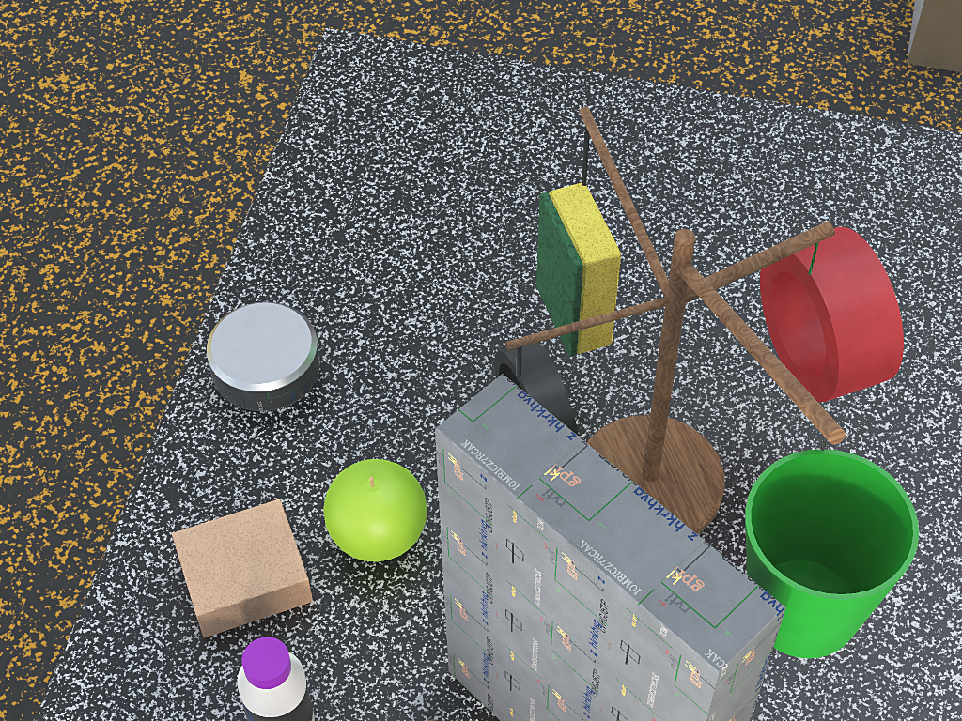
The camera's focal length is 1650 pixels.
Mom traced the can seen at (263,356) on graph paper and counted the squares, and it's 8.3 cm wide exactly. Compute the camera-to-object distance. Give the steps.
True span ≈ 8.3 cm (your figure)
Opposite edges: (210, 367), (318, 345)
Span in pixels = √((318 - 210)² + (367 - 345)²) = 110 px
Distance from the camera = focal length × true span / span in pixels = 1650 × 8.3 / 110 = 124.5 cm
